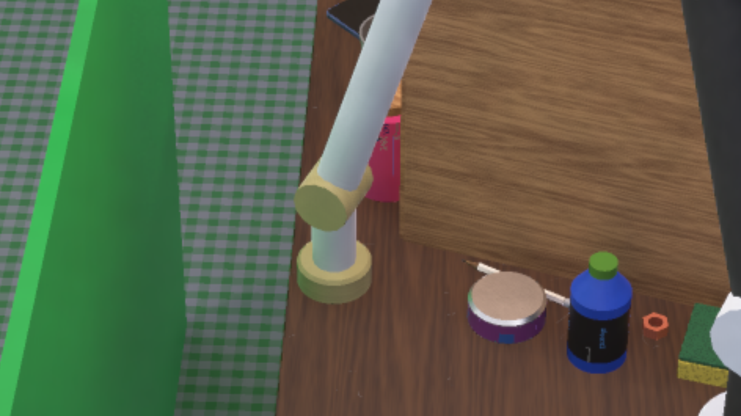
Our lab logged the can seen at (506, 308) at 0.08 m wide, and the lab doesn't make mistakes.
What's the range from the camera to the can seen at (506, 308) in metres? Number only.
2.73
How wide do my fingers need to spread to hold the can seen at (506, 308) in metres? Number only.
0.08
